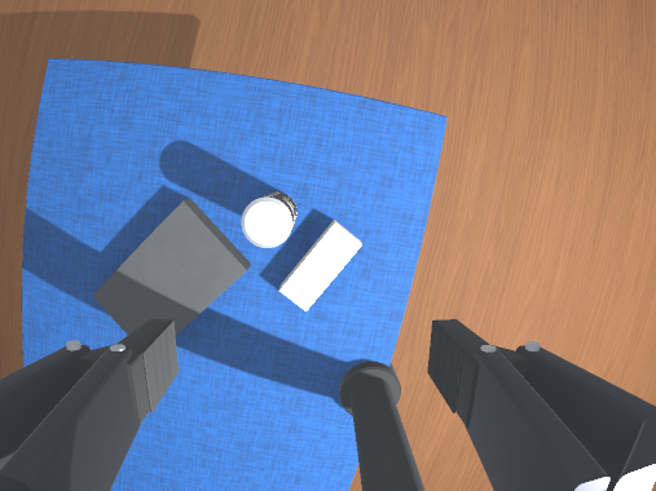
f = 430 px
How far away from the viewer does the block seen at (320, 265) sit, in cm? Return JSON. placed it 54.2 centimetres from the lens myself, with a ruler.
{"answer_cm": 54.2}
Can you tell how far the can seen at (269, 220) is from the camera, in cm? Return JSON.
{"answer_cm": 42.9}
